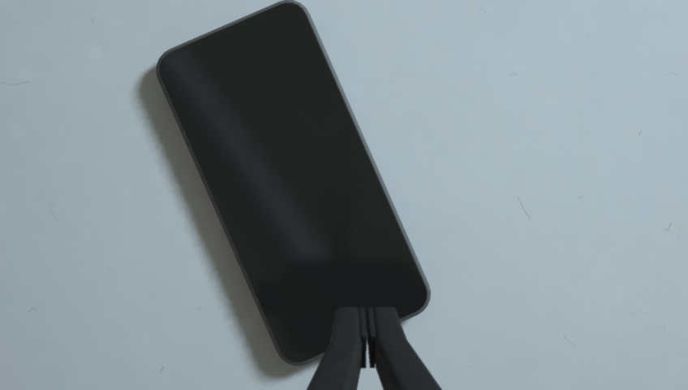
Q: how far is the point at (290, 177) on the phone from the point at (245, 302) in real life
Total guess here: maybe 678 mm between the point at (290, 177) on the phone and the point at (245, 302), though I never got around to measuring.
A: 63 mm
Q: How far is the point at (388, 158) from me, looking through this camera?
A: 283 mm
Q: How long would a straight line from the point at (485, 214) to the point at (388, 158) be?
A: 53 mm
